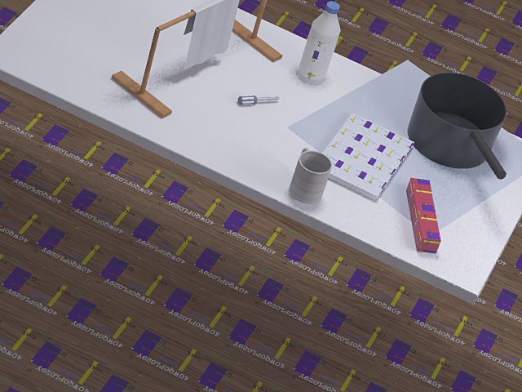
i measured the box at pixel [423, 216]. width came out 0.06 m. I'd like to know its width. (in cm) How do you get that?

Real size = 6.0 cm (from the question)
There's nothing to calculate: the width is 6.0 cm.
